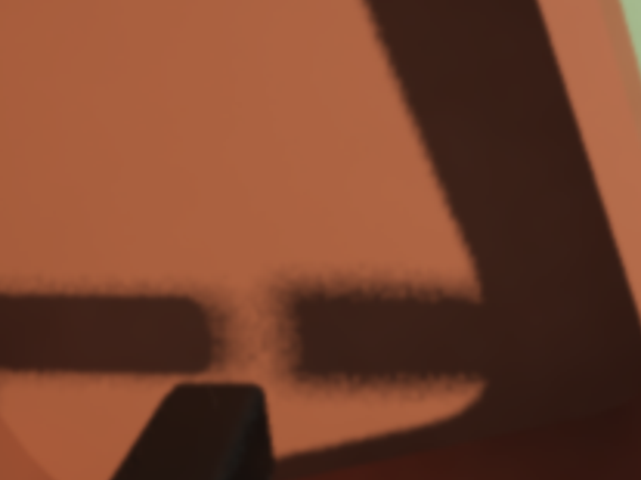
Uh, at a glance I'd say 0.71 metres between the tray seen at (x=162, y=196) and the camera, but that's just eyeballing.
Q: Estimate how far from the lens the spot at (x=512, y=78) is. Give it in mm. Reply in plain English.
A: I'd say 106 millimetres.
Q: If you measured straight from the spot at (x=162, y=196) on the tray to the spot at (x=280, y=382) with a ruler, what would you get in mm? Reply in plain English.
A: Roughly 29 millimetres.
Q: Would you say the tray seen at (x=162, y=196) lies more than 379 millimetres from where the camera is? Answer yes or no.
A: no
